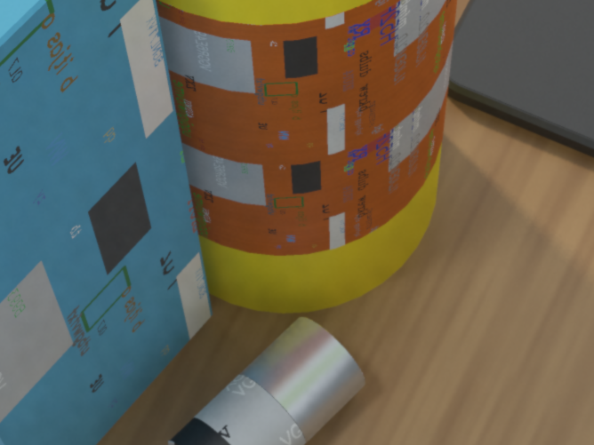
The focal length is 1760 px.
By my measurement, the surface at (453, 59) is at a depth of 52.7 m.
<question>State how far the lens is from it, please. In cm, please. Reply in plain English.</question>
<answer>About 52.7 cm, going by the photo. Is 52.7 m a typo?</answer>
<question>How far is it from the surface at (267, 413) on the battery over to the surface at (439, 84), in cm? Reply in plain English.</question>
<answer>It comes to 9.9 cm.</answer>
